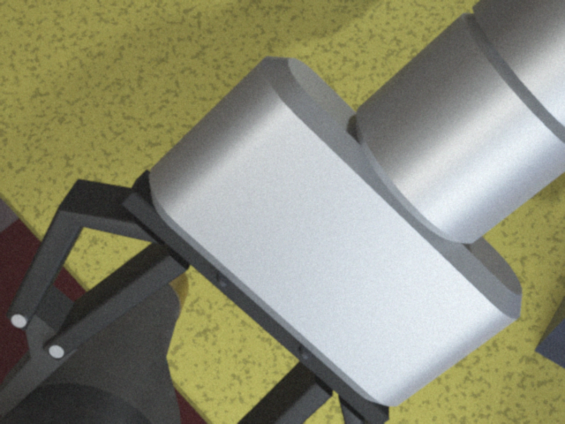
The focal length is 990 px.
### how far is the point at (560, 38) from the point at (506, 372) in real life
0.468 m

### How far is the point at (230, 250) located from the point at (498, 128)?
0.083 m

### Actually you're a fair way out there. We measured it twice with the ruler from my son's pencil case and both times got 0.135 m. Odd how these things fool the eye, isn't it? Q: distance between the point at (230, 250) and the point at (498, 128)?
0.135 m

